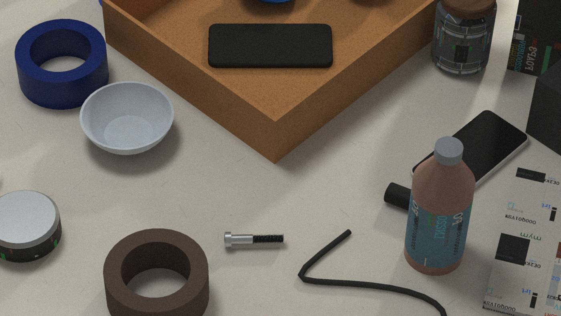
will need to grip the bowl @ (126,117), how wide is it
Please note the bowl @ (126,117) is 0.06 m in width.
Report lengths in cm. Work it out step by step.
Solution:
Real size: about 6.0 cm (given)
There's nothing to calculate: the width is 6.0 cm.
